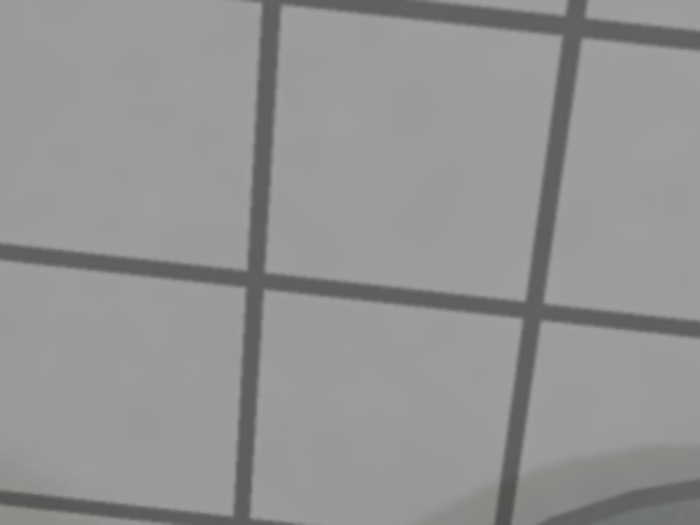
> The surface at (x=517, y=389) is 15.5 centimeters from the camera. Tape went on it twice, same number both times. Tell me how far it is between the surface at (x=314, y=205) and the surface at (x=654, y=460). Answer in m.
About 0.052m
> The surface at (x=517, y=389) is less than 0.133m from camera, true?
No
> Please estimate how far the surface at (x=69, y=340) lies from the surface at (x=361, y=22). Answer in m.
About 0.053m
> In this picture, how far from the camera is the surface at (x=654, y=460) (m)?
About 0.156m
